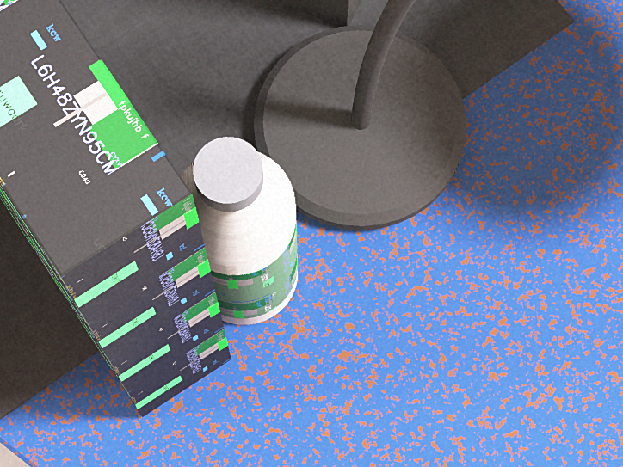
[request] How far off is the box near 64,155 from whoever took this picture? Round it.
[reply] approximately 62 centimeters
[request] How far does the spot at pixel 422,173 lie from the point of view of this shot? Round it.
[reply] approximately 91 centimeters
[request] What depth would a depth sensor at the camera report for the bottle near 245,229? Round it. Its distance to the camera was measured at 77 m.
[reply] I think there's been a mix-up: it looks like 77 centimeters, not 77 m.
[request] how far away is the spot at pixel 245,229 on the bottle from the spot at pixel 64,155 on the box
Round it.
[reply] approximately 16 centimeters
